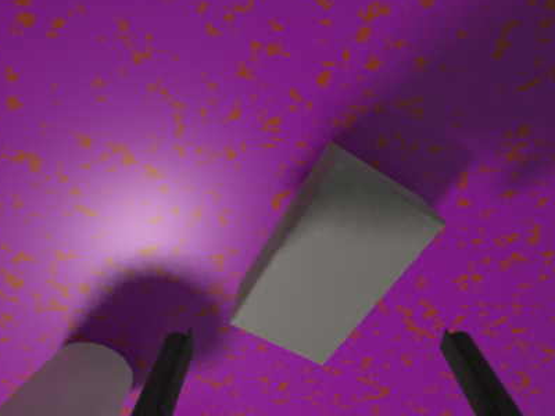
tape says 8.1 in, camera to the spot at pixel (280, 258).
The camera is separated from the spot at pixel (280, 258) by 8.1 in.
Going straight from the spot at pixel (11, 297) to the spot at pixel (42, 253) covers 2.4 in.
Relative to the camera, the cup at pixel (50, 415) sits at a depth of 9.4 in.
